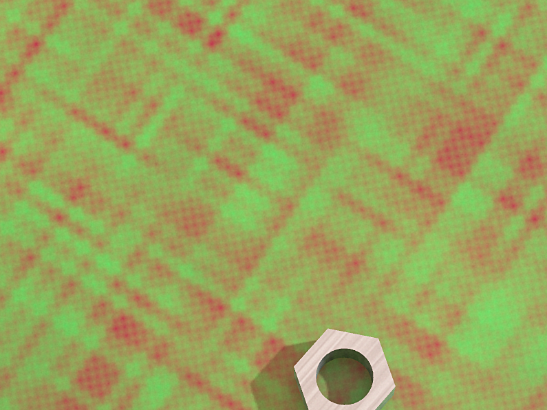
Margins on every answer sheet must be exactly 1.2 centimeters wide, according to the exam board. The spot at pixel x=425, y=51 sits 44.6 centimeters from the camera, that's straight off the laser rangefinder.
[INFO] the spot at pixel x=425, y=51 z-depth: 44.6 centimeters
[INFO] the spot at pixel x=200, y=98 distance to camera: 44.4 centimeters
